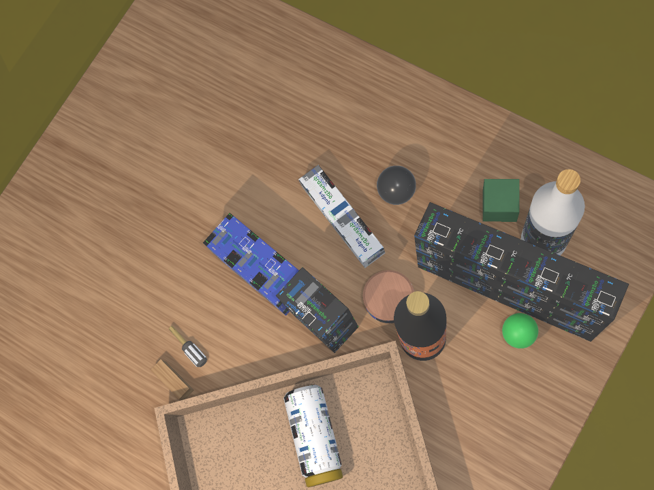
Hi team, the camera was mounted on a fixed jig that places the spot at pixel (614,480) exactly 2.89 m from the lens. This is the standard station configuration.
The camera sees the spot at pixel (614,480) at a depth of 2.89 m.
